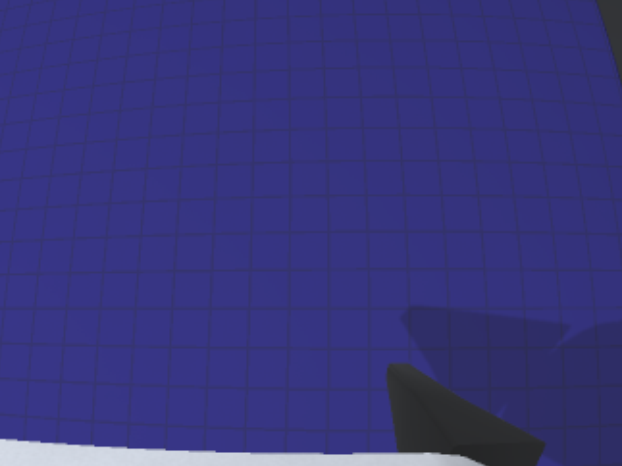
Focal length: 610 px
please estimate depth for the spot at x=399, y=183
about 0.252 m
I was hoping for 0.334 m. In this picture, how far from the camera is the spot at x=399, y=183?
about 0.252 m
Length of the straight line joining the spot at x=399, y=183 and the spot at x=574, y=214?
about 0.077 m
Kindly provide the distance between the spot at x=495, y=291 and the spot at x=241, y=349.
about 0.103 m
